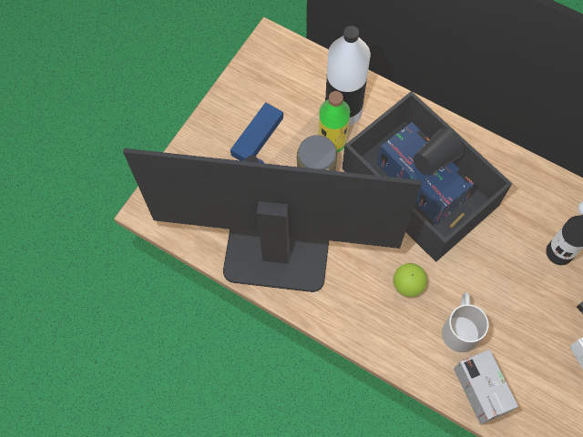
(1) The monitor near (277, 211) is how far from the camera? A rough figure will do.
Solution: about 1.5 meters
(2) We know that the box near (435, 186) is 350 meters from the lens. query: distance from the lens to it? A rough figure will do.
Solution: I think there's been a mix-up: it looks like 1.7 meters, not 350 meters.
